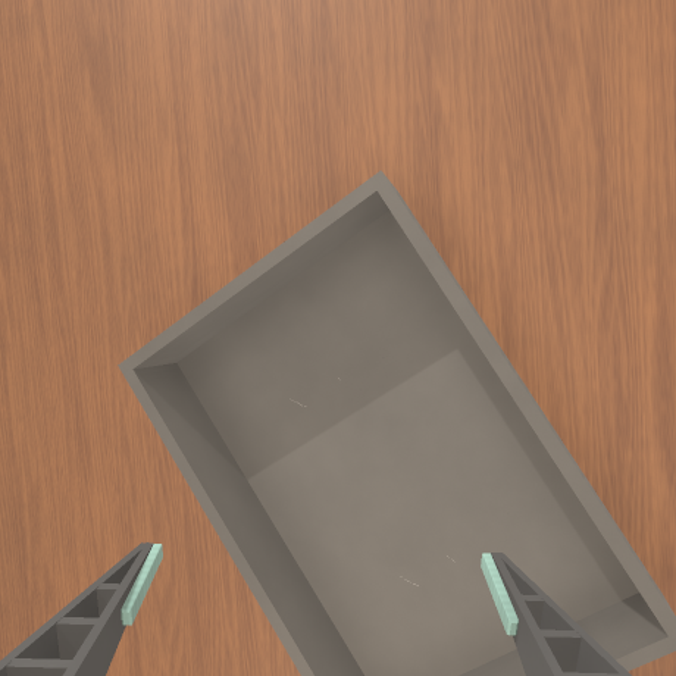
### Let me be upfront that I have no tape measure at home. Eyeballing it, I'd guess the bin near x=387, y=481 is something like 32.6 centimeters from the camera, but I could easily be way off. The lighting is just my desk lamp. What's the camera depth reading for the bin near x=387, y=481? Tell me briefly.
38.2 centimeters from the camera.

